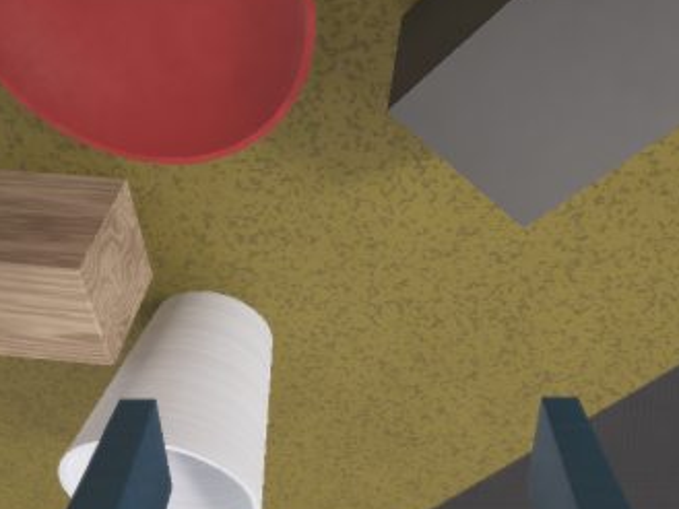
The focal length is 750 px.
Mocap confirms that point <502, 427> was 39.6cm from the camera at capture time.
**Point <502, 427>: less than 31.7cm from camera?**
no

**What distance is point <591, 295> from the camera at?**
32.2cm

